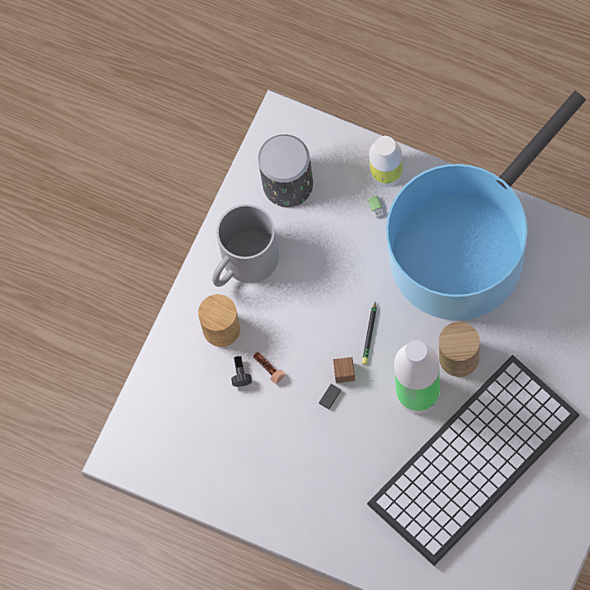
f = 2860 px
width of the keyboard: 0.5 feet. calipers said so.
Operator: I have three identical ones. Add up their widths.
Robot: Going by the figure you gave, it's 1.5 feet.
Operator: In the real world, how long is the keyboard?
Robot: 1.2 feet.
